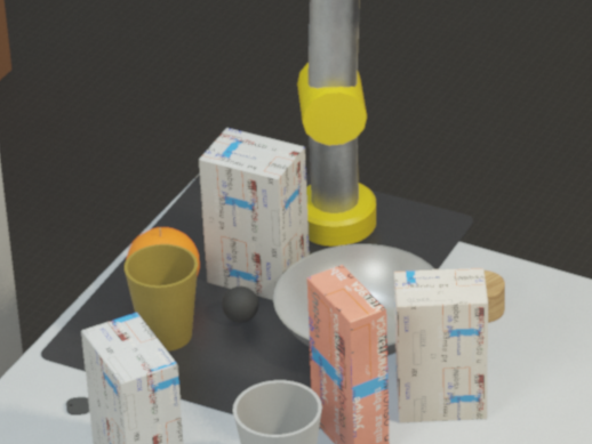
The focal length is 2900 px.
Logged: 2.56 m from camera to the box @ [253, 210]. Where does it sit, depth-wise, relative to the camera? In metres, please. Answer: 2.56 m.
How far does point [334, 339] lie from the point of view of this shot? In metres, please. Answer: 2.37 m.
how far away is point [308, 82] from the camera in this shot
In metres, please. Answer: 2.61 m.
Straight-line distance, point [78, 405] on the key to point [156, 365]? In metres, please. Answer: 0.19 m.
